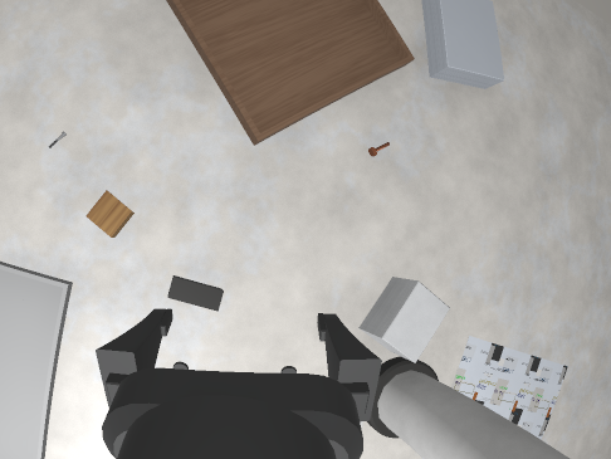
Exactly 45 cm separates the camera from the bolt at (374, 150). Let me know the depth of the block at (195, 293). 38.3 cm
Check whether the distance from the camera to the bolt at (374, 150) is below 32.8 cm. no
